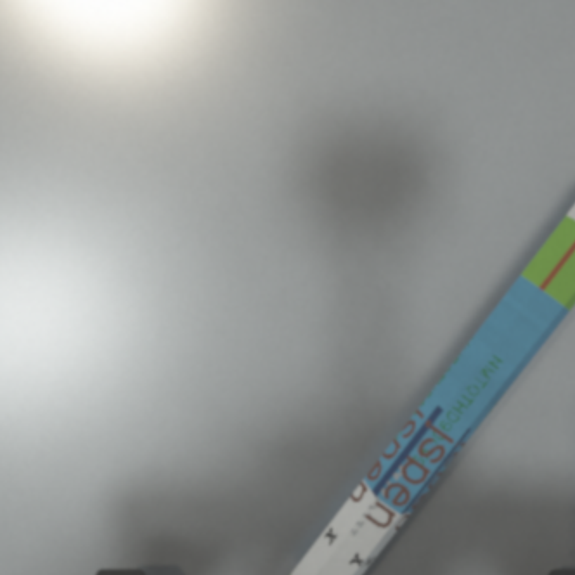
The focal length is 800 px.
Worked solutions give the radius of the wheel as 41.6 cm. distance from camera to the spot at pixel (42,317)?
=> 14.9 cm
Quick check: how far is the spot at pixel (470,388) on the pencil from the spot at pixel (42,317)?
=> 7.8 cm
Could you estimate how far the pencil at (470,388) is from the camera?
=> 13.3 cm
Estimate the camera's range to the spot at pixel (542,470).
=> 14.3 cm
